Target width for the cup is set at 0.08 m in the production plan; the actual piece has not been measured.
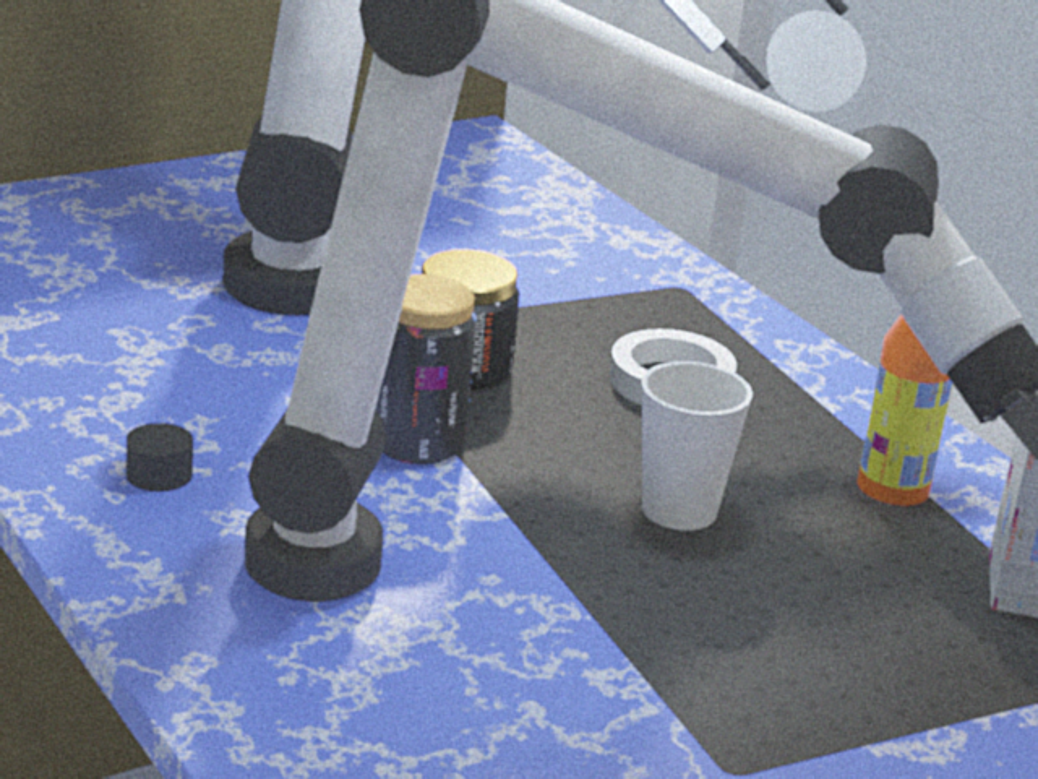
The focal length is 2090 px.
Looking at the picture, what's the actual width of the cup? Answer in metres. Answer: ~0.07 m.
